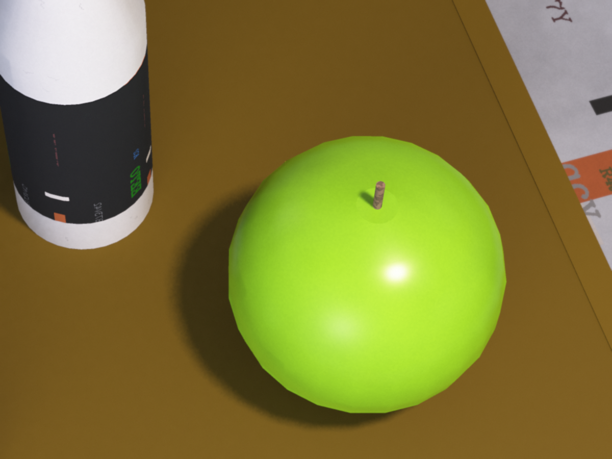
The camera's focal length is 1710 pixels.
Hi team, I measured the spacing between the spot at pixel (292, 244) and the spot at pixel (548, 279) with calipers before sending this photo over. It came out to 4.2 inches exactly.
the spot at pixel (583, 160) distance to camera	31.1 inches
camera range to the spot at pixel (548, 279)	20.2 inches
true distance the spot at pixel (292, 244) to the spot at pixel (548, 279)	4.2 inches
